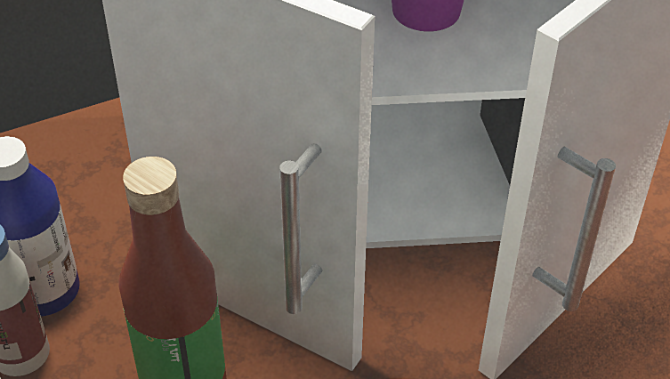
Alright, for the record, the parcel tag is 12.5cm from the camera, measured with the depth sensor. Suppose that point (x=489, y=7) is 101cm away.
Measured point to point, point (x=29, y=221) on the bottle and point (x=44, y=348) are 11.9cm apart.
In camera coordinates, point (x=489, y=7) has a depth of 101cm.
